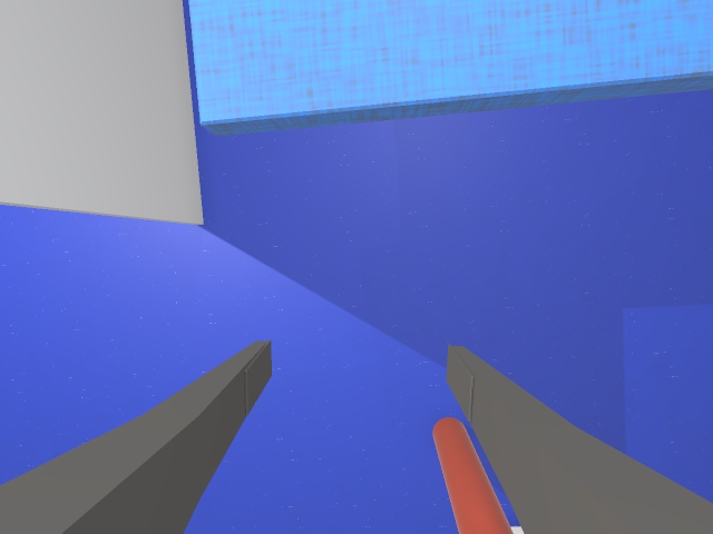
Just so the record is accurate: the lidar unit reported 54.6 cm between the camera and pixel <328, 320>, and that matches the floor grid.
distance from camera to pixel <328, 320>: 54.6 cm.
